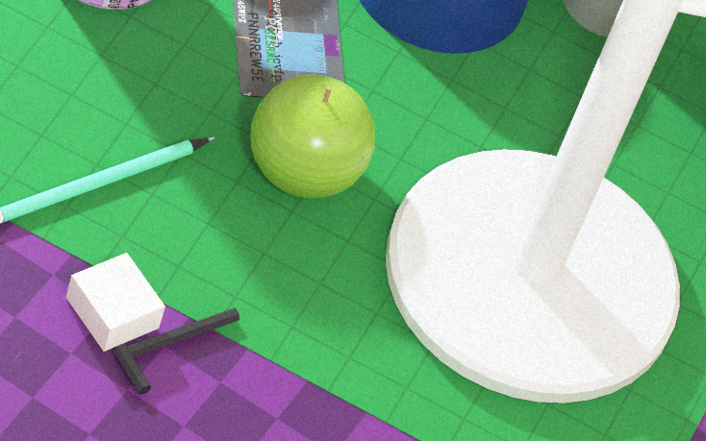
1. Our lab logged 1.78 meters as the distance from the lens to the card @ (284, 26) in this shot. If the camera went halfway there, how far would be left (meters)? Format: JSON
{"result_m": 0.89}
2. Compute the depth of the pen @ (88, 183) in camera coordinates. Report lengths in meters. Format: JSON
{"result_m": 1.69}
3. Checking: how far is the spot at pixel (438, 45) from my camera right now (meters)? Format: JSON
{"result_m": 1.79}
